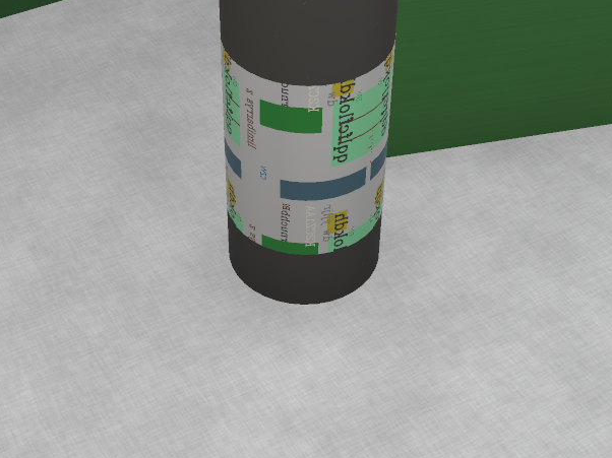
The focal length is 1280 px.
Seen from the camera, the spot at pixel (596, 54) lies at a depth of 0.79 m.
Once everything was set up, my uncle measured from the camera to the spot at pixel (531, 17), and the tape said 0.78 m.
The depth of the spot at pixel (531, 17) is 0.78 m.
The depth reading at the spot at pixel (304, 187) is 0.675 m.
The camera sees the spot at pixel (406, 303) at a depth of 0.742 m.
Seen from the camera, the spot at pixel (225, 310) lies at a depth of 0.736 m.
